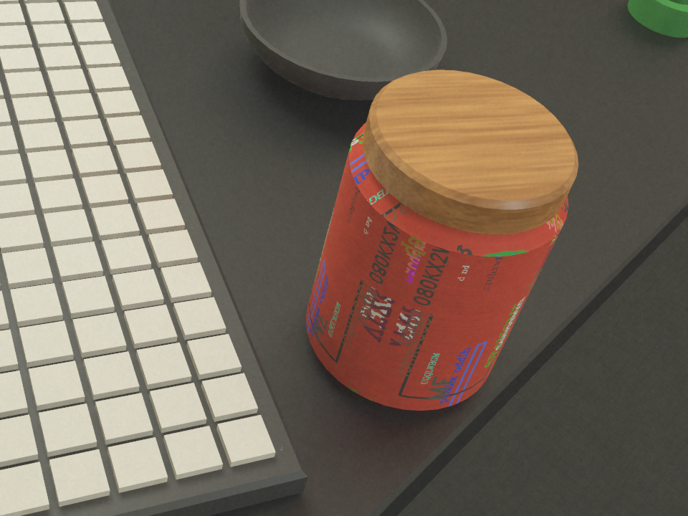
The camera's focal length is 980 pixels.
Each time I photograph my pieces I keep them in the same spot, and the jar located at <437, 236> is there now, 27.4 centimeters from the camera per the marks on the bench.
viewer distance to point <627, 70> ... 52 centimeters
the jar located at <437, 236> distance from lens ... 27.4 centimeters
